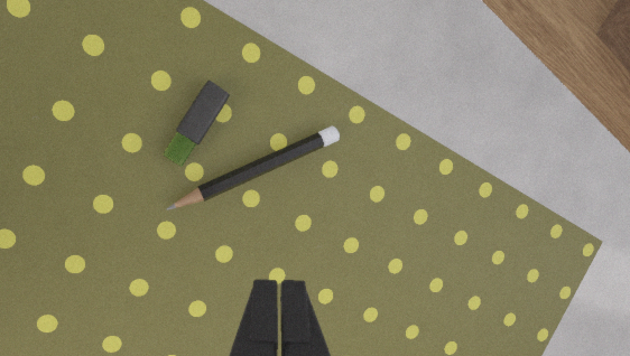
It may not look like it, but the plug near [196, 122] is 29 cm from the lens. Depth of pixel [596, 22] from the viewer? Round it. Roughly 190 cm.
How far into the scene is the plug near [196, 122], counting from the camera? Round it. 29 cm.
